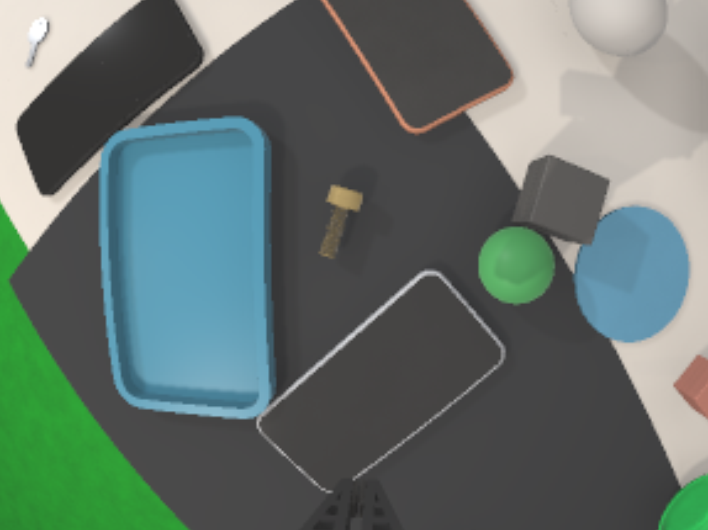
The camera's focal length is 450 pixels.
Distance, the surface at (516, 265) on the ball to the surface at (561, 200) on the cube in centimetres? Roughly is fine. 4 cm
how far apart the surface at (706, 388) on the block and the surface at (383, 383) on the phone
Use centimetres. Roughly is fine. The distance is about 22 cm.
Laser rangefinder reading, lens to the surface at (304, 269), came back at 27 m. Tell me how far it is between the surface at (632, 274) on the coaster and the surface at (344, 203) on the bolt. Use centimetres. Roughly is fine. roughly 19 cm
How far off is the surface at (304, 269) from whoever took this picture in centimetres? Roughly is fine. It looks closer to 27 cm, so I'd double-check that 27 m.
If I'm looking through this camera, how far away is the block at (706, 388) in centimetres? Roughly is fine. Around 22 cm.
